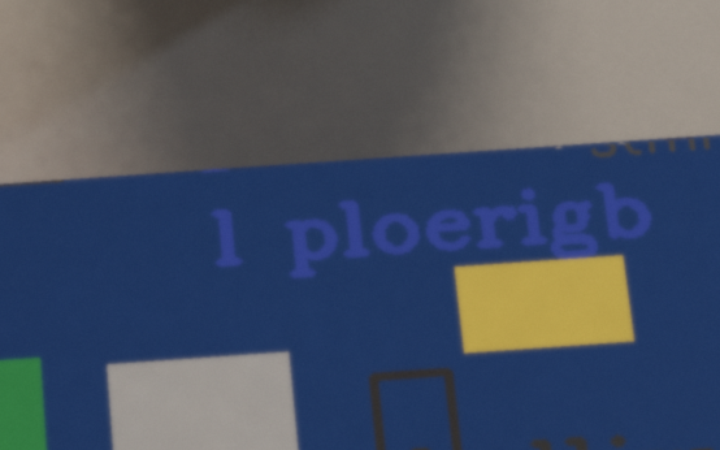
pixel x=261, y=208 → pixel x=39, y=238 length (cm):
2.8
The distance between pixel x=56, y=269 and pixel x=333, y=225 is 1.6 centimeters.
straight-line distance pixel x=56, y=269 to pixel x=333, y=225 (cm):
1.6
